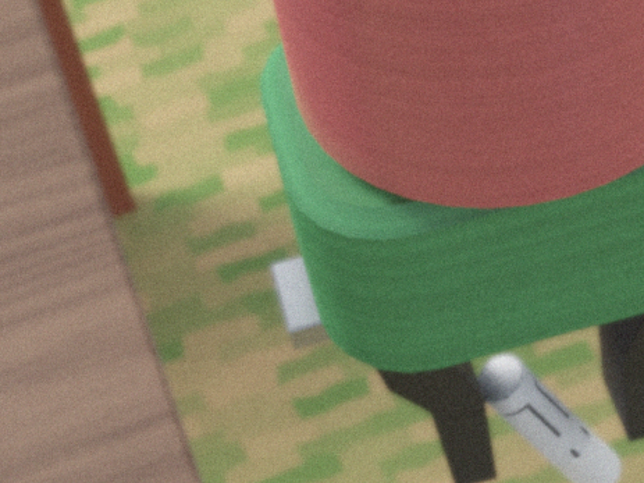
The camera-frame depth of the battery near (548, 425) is 38.8 centimeters.
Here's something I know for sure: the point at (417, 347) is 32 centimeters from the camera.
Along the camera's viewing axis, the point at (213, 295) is 154 centimeters out.
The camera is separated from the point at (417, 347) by 32 centimeters.
